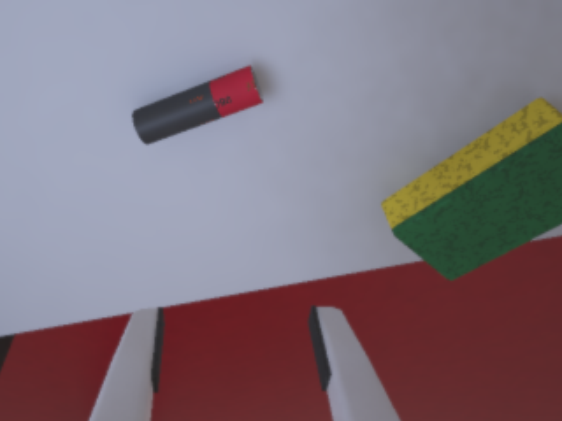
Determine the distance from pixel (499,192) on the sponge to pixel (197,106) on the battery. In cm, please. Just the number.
18
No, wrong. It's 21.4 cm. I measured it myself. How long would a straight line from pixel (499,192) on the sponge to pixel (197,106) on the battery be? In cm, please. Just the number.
21.4
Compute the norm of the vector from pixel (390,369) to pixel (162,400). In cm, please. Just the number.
138
